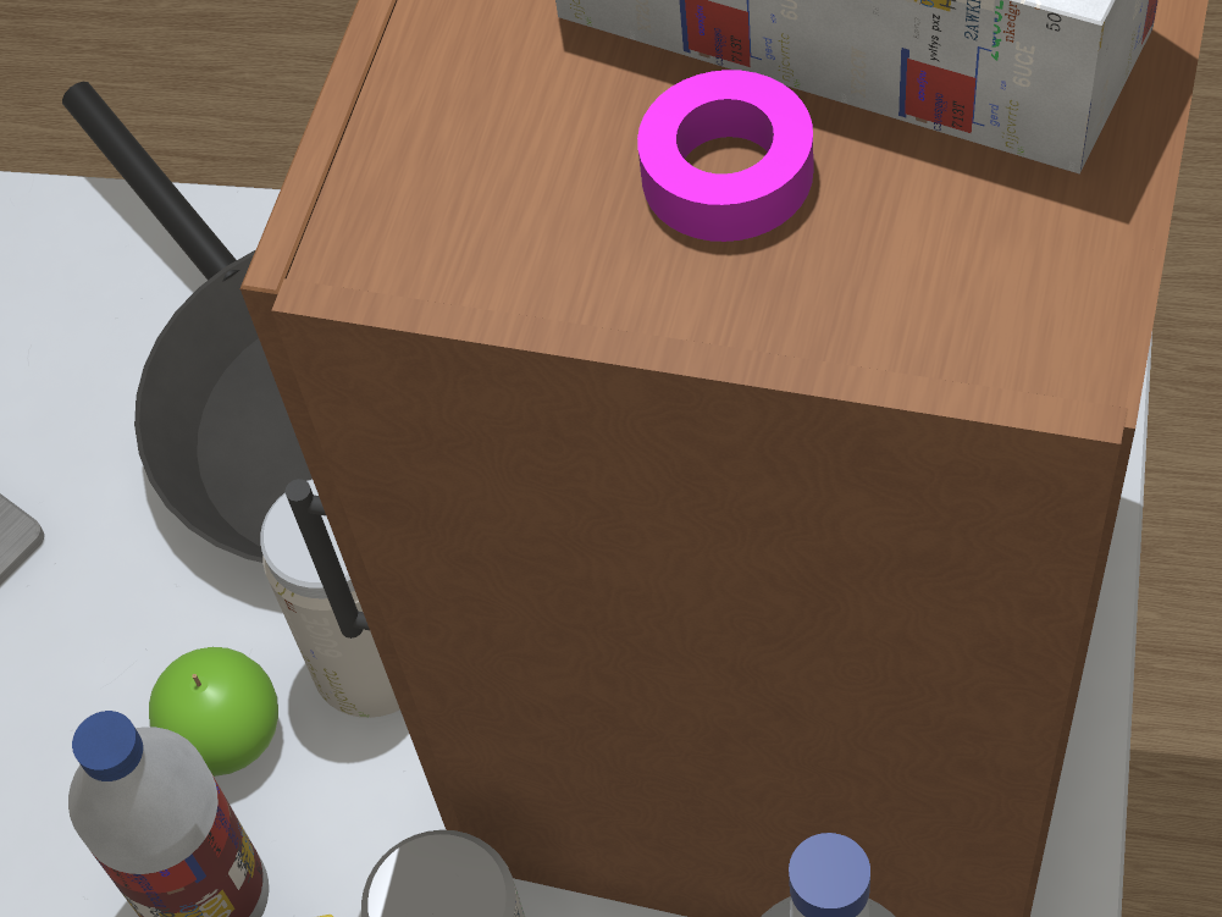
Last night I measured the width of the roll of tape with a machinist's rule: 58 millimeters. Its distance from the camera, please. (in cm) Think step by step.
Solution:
Physical size ≈ 5.8 cm (your figure)
Endpoints: (639, 155), (812, 155)
Size in the image = 812 − 639 = 173 px
Focal length ≈ 2200 px
Distance from the camera = focal length × physical size / size in the image = 2200 × 5.8 / 173 = 73.8 cm
